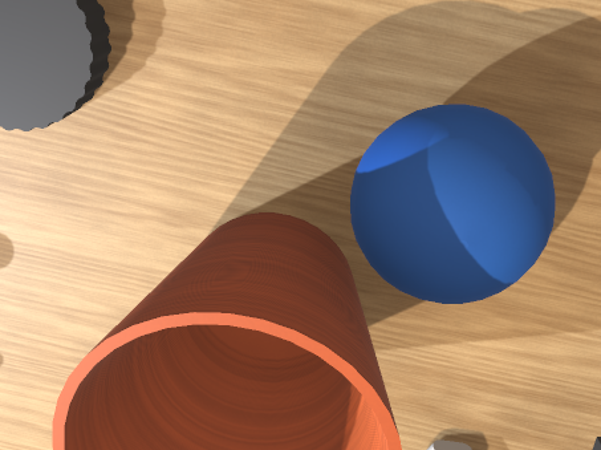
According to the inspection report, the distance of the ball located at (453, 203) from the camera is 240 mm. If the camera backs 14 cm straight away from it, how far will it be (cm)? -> 38 cm
